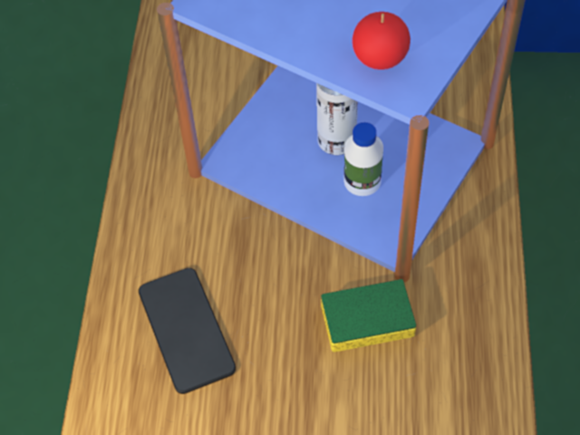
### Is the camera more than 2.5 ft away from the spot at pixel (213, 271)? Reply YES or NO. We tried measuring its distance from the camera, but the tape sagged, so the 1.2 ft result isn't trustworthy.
YES.

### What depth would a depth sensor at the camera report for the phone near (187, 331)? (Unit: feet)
4.2

